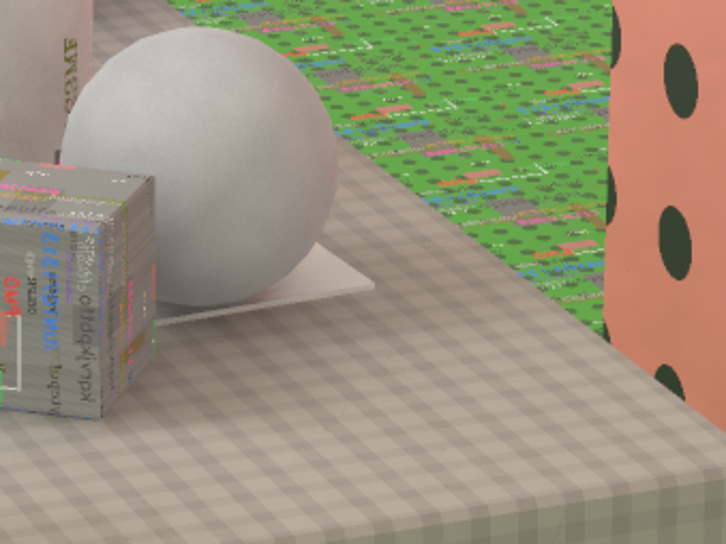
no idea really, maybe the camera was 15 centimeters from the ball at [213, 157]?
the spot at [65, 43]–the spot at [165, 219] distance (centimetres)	10.5
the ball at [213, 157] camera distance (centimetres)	109.8
